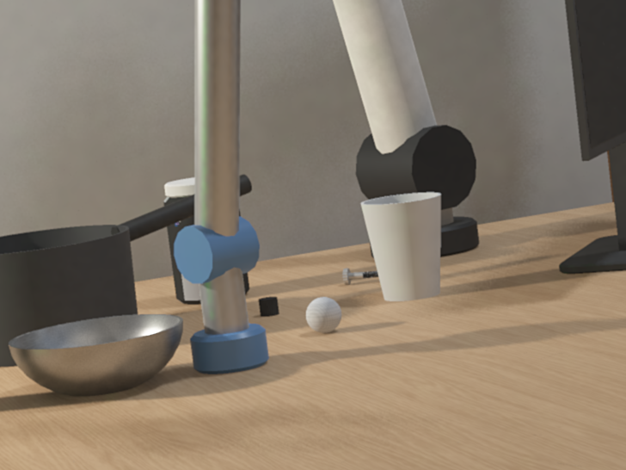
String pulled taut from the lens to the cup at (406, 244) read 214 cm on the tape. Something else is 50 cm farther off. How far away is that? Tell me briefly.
Going by the figure you gave, it's 264 cm.
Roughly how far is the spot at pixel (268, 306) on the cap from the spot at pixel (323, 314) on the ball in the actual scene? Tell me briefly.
It comes to 18 cm.
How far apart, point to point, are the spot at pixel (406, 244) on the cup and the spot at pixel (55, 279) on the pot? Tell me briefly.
38 cm
